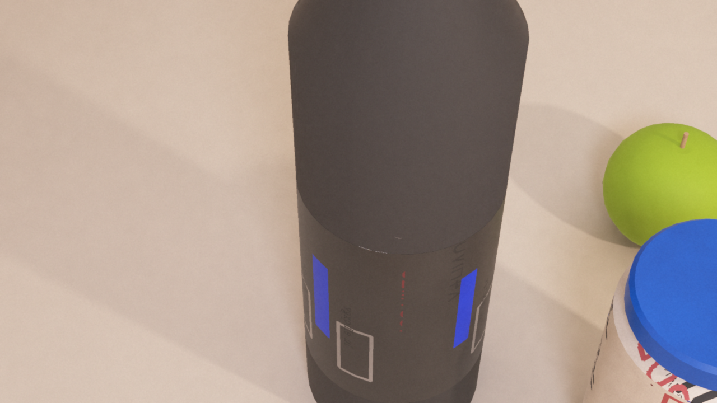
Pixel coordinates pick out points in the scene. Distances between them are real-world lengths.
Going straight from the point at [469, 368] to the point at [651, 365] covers 0.11 metres.
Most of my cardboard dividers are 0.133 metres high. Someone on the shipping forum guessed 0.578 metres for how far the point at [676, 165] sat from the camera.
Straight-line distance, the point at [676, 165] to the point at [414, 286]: 0.203 metres.
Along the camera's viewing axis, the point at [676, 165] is 0.615 metres out.
